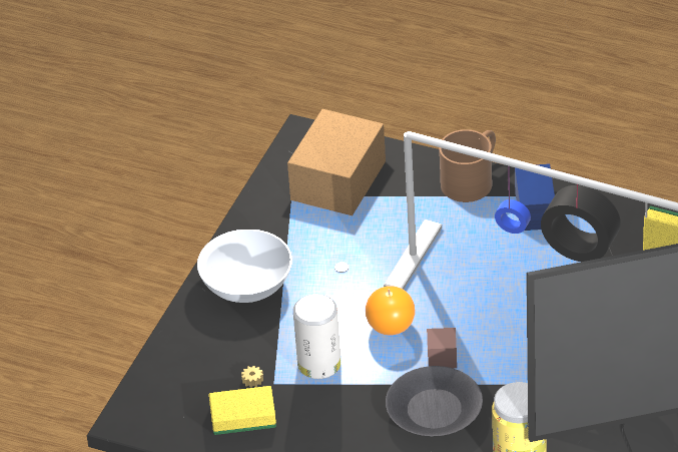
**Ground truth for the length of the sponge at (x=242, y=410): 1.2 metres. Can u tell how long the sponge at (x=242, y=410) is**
That 1.2 metres doesn't fit this picture. I'd estimate 0.09 metres.

